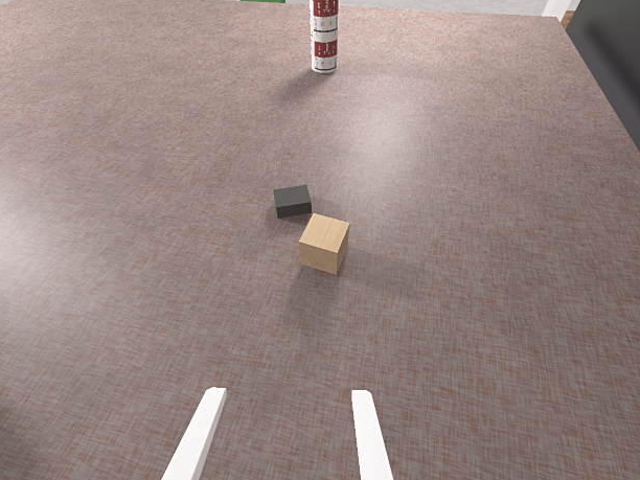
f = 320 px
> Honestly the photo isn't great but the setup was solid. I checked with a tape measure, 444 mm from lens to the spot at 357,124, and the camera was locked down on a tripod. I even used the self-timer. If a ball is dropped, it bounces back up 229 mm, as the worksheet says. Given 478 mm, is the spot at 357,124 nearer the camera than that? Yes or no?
Yes
